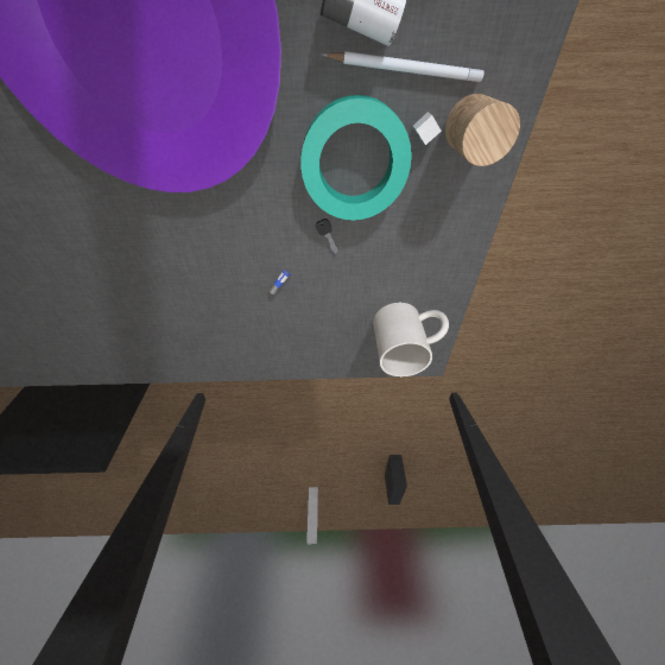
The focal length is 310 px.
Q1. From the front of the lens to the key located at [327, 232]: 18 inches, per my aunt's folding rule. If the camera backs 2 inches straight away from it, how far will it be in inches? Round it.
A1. 20

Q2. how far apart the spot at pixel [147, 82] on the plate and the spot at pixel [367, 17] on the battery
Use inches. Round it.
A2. 9

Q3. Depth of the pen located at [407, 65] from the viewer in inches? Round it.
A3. 13

